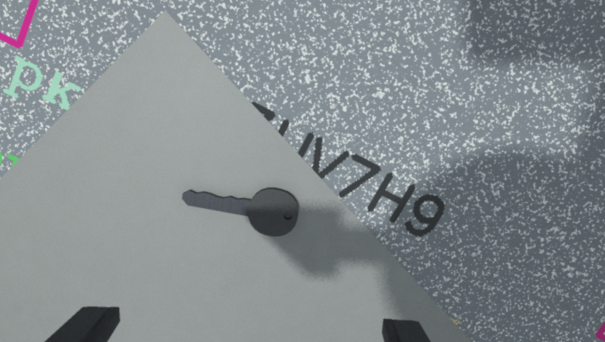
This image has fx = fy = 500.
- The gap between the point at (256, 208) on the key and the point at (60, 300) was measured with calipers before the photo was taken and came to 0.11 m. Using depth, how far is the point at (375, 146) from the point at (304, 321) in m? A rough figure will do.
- roughly 0.09 m
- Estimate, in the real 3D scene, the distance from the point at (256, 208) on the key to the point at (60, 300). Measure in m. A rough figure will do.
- 0.11 m
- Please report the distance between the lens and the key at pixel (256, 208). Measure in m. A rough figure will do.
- roughly 0.23 m
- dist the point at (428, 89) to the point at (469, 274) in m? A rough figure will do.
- roughly 0.09 m
